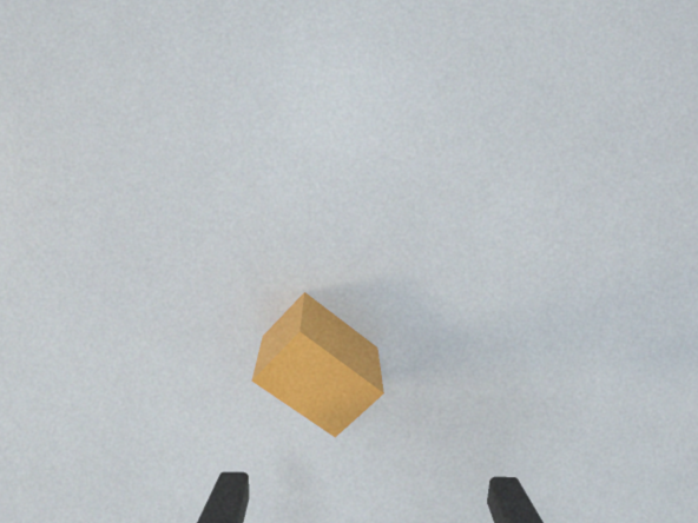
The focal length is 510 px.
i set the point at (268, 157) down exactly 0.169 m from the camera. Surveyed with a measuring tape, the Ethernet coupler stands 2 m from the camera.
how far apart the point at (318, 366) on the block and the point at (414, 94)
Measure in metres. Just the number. 0.093
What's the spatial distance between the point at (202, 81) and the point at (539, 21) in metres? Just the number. 0.105
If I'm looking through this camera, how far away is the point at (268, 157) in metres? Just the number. 0.169
